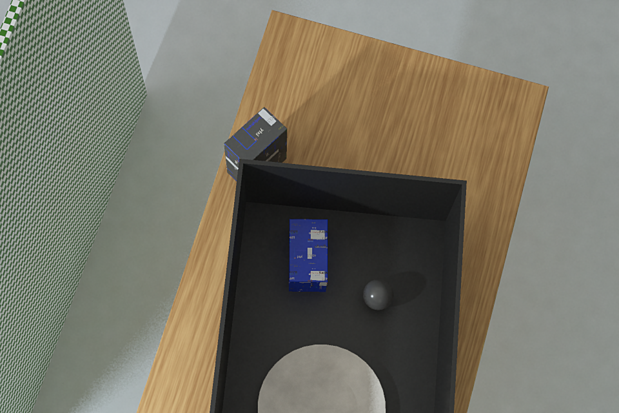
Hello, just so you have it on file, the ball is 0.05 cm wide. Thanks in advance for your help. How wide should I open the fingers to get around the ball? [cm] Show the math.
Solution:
0.05 cm can't be right, so I'll go by the picture.
Distance: about 223.7 cm
Edge pixels: (365, 301), (391, 287)
Apparent size = sqrt((391 - 365)^2 + (301 - 287)^2) = 30 px
Focal length: about 1220 px
Real size = distance * apparent size / focal length = 223.7 * 30 / 1220 = 5.5 cm
